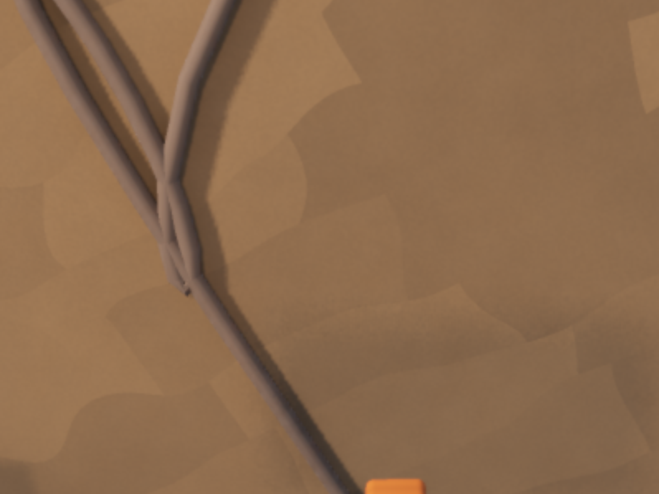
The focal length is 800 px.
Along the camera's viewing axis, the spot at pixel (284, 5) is 13cm out.
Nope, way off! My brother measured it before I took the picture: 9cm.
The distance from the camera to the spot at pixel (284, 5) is 9cm.
